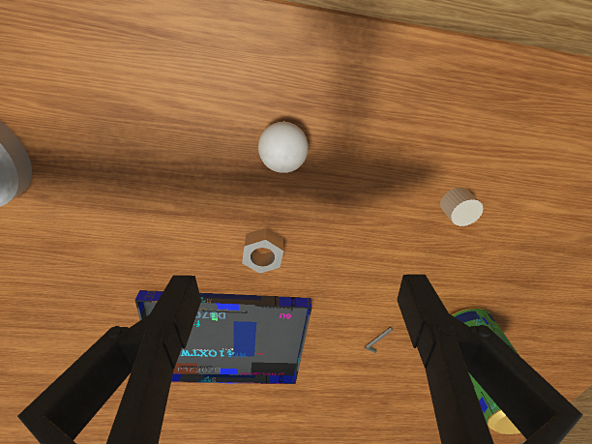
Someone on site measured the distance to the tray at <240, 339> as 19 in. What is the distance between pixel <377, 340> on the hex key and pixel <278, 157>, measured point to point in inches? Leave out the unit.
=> 14.4
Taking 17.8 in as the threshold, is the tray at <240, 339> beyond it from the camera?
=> yep
